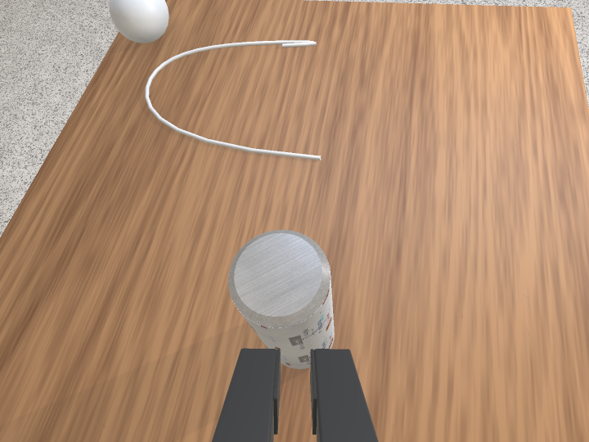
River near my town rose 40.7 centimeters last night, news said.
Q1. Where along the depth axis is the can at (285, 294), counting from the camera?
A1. about 20.3 centimeters

